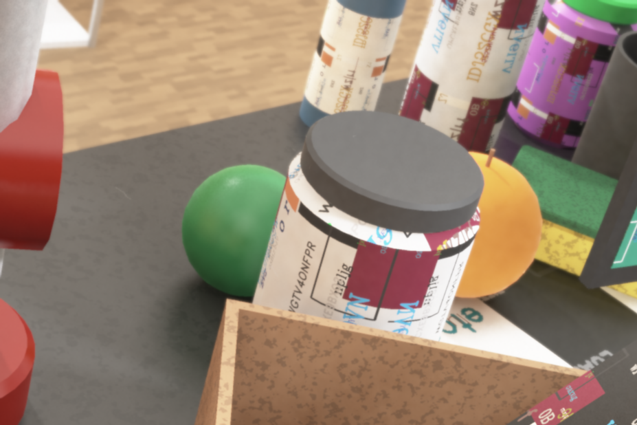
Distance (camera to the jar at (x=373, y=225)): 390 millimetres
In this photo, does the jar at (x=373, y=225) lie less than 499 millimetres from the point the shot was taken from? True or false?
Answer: True.
